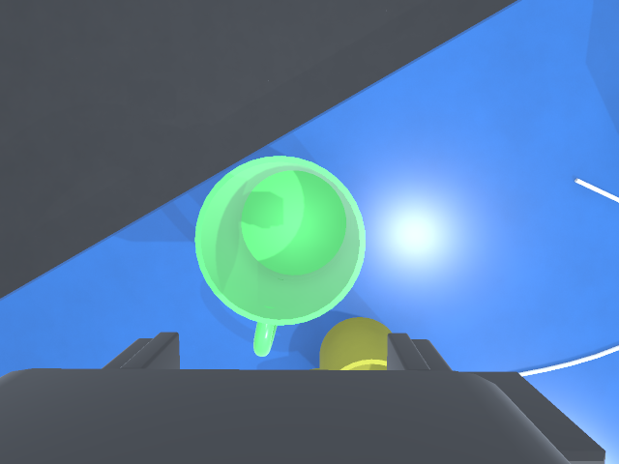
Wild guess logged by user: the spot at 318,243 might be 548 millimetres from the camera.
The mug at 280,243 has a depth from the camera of 324 millimetres.
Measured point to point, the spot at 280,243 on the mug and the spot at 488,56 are 212 millimetres apart.
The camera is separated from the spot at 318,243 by 323 millimetres.
